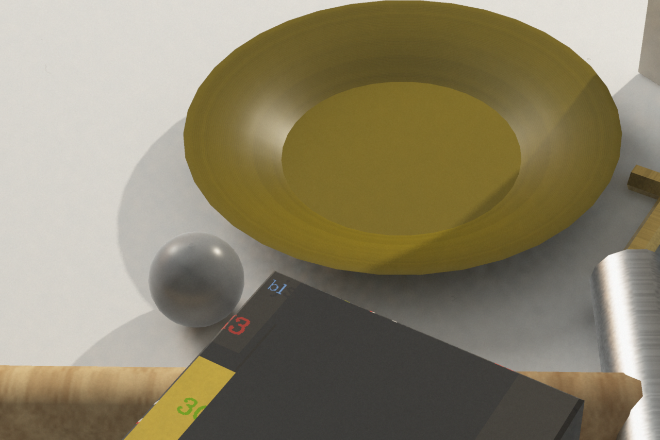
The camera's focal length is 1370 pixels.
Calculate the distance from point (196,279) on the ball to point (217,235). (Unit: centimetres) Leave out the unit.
5.4

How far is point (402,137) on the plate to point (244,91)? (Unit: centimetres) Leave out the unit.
6.1

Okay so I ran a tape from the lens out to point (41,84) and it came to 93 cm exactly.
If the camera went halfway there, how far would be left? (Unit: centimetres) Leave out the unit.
46.5

